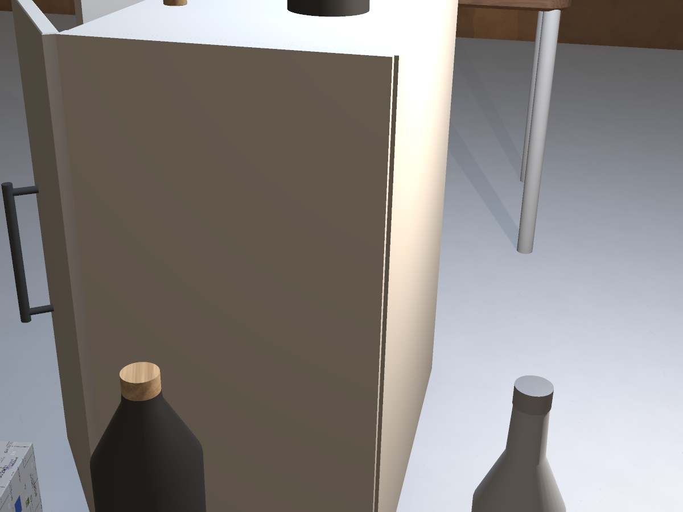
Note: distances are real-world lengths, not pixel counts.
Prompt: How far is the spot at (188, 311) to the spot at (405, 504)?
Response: 387 millimetres

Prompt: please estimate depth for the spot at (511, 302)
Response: 1480 millimetres

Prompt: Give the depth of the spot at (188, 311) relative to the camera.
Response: 797 millimetres

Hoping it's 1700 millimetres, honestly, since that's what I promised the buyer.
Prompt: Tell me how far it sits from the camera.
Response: 797 millimetres

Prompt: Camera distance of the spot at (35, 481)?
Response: 866 millimetres

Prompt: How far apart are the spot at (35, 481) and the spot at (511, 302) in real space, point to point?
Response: 845 millimetres

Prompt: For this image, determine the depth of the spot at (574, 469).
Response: 1092 millimetres

